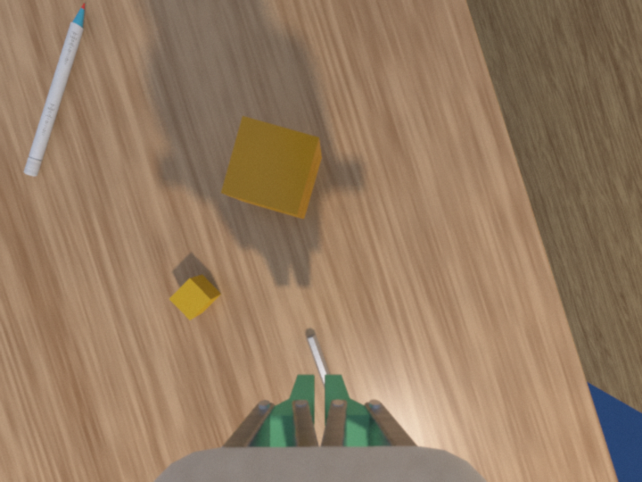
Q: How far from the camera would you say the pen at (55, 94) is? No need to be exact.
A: 23cm from the camera.
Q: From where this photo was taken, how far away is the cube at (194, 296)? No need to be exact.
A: Maybe 22cm.
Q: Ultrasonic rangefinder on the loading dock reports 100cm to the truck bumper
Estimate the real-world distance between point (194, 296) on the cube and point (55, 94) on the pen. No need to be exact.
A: Just about 19cm.
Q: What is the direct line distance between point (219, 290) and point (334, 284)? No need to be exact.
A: 9cm or so.
